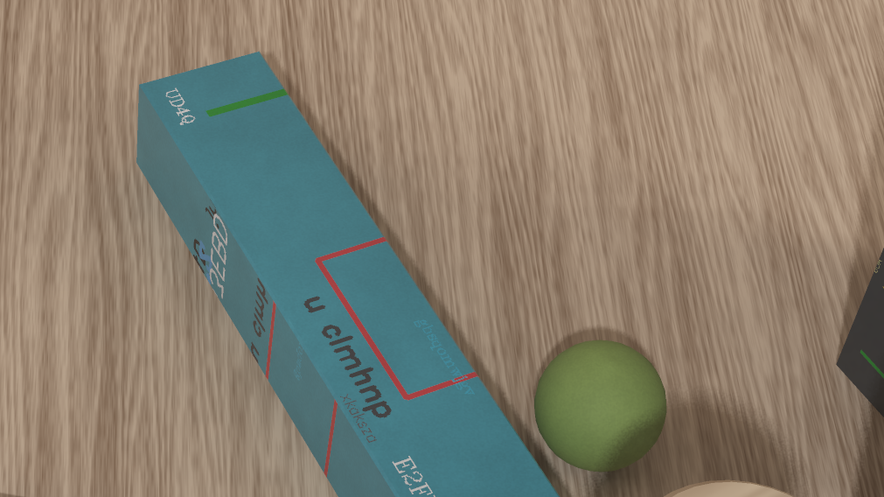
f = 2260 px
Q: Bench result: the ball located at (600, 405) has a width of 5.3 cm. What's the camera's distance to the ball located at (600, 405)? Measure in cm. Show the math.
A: Actual size ≈ 5.3 cm, as given
Opposite edges: (544, 439), (656, 372)
Size in pixels = √((656 - 544)² + (439 - 372)²) = 131 px
Depth = focal length · actual size / size in pixels = 2260 · 5.3 / 131 = 91.4 cm
